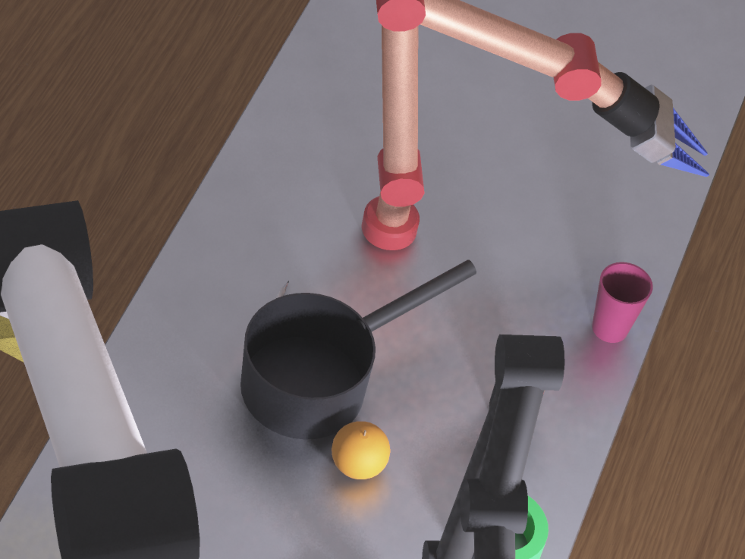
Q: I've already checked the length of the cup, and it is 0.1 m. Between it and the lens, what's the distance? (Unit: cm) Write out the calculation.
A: Real size ≈ 10.0 cm (from the question)
Opposite edges: (596, 335), (636, 266)
Size in the image = sqrt((636 - 596)^2 + (335 - 266)^2) = 80 px
Focal length ≈ 2110 px
Distance from the camera = focal length * real size / size in the image = 2110 * 10.0 / 80 = 263.8 cm
